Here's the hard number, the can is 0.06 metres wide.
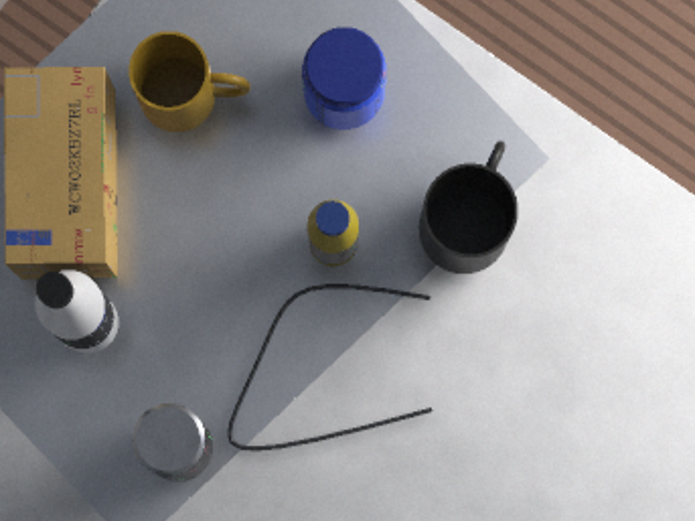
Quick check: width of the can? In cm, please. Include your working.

Physical span ≈ 6.0 cm, as given
Answer: 6.0 cm
